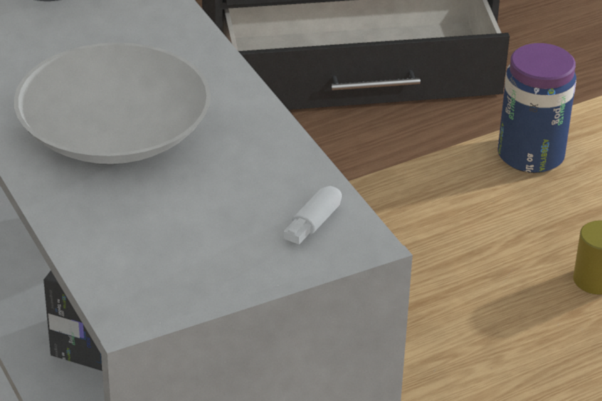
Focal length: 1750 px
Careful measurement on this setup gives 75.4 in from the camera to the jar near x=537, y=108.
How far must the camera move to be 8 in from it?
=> Going by the figure you gave, it's 67.4 in.
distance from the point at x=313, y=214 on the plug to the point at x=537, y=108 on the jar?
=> It comes to 31.5 in.
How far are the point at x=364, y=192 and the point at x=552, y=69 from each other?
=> It comes to 9.7 in.
